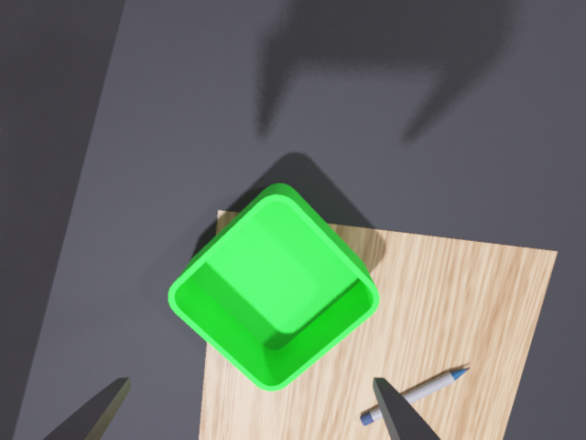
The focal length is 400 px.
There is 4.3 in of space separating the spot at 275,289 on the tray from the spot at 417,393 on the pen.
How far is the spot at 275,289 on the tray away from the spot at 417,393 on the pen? 4.3 in
